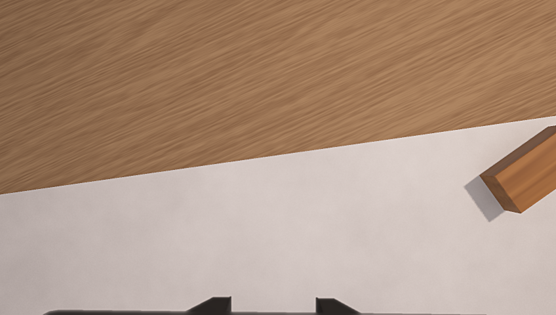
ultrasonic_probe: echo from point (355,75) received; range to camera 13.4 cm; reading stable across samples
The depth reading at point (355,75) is 13.4 cm.
